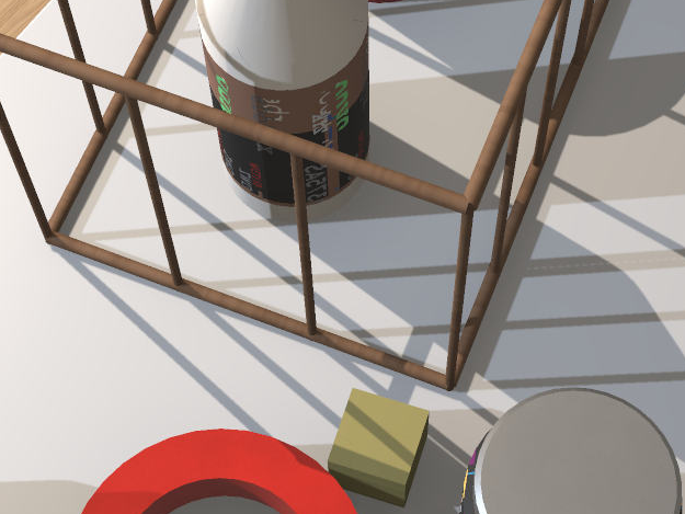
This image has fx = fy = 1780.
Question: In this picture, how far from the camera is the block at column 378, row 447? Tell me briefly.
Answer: Approximately 67.8cm.

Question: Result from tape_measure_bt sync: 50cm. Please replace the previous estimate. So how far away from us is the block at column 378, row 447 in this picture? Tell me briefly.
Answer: Based on your figure, 50cm.

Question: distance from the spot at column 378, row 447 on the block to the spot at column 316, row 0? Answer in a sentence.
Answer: I get 12.8cm.

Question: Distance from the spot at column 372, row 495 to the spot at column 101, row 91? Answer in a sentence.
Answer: It comes to 16.1cm.

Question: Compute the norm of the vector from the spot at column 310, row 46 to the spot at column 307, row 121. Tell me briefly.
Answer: Straight line: 3.6cm.

